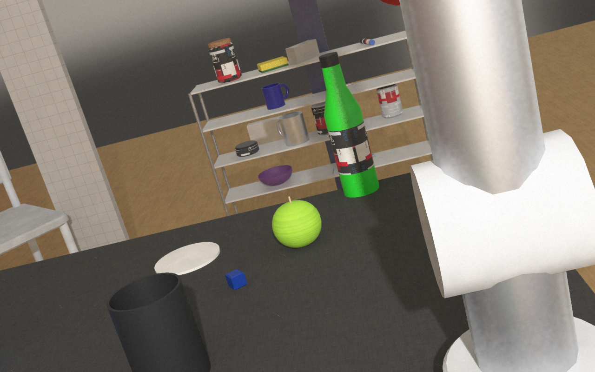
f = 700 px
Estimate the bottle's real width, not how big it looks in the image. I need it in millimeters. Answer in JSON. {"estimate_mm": 59}
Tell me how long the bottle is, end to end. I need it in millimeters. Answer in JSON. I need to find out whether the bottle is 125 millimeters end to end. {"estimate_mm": 234}
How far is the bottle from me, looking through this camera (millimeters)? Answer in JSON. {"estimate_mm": 1109}
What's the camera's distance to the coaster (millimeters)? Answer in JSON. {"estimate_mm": 1075}
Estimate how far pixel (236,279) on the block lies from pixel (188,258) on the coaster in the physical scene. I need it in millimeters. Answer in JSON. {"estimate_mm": 168}
